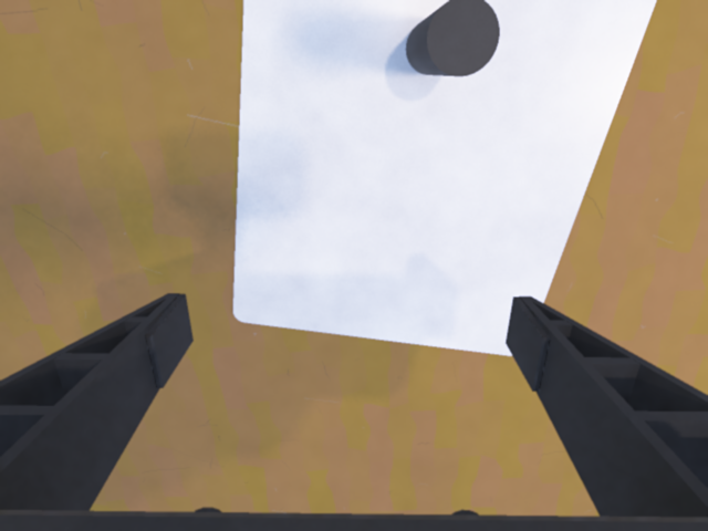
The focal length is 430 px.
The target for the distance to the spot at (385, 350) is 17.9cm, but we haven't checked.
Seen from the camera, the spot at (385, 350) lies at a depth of 30.2cm.
